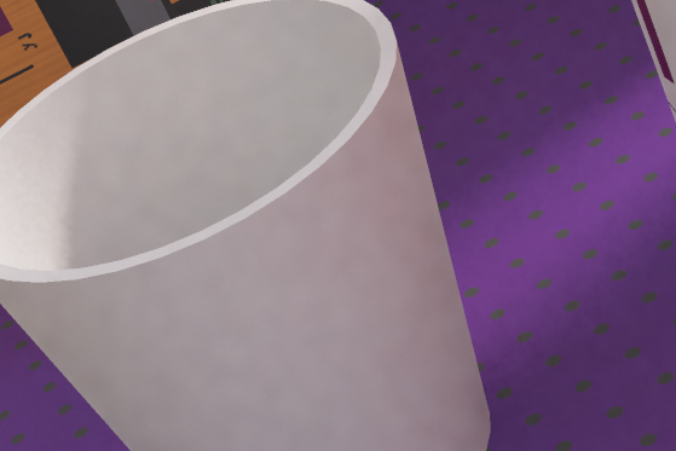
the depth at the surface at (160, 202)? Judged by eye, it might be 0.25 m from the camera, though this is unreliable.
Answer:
Around 0.412 m.
